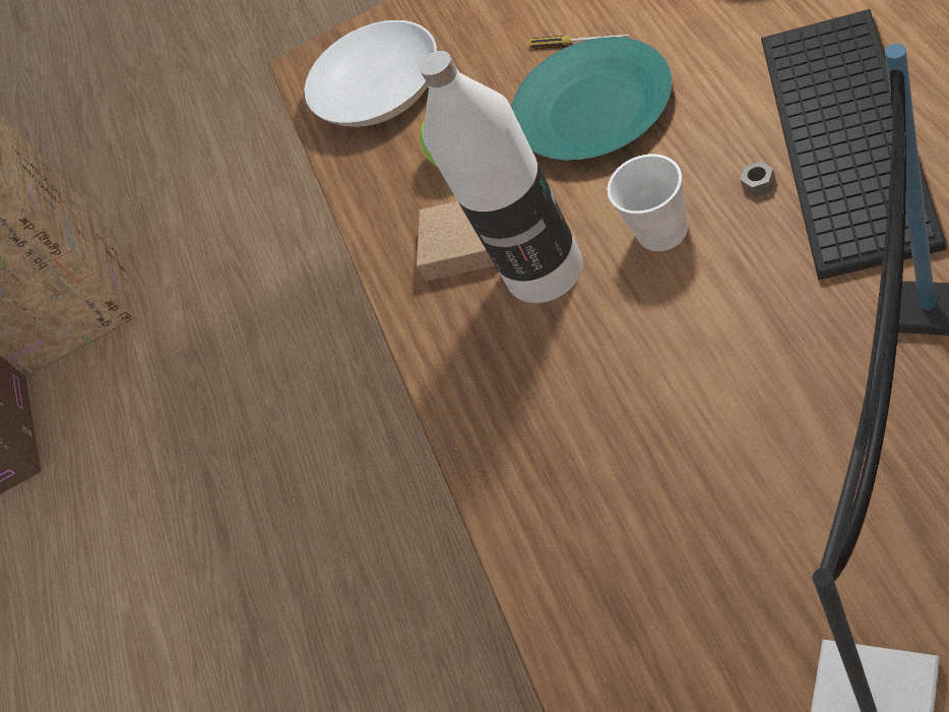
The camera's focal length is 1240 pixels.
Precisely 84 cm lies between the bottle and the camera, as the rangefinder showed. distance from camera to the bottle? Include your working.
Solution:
Distance = 84.0 cm (as stated)
Answer: 84.0 cm
